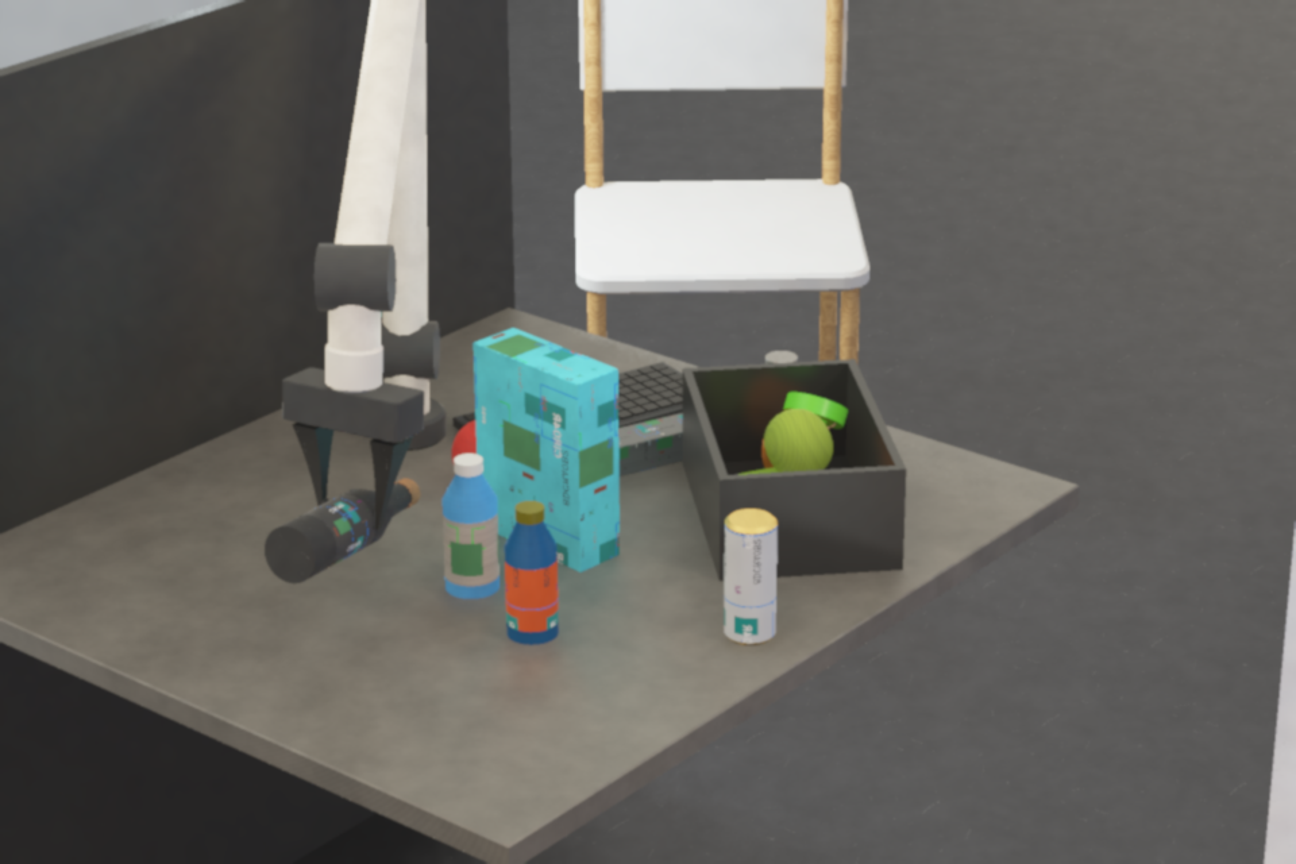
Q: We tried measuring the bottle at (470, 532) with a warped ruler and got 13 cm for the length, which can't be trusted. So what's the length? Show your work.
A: Distance from the camera: about 320.8 cm
Edge pixels: (468, 454), (472, 598)
Size in the image = sqrt((472 - 468)^2 + (598 - 454)^2) = 144 px
Focal length: about 3050 px
Actual size = distance from the camera * size in the image / focal length = 320.8 * 144 / 3050 = 15.1 cm
